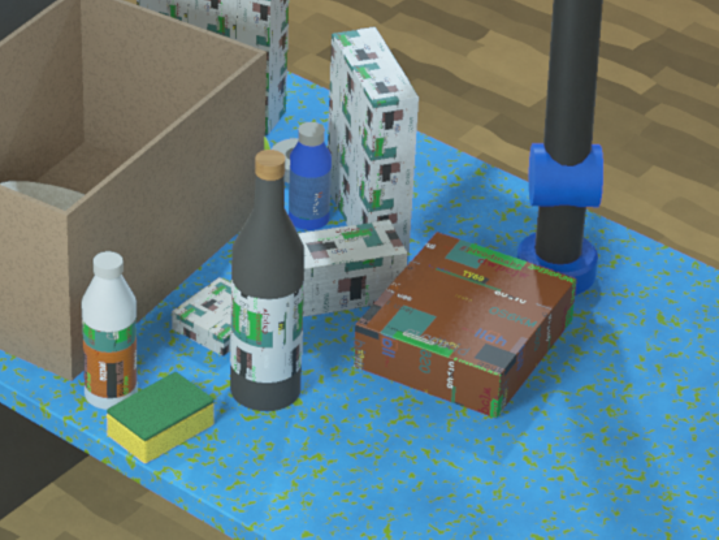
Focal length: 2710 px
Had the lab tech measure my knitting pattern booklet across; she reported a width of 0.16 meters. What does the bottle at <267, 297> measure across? roughly 0.07 meters
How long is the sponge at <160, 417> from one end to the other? roughly 0.11 meters
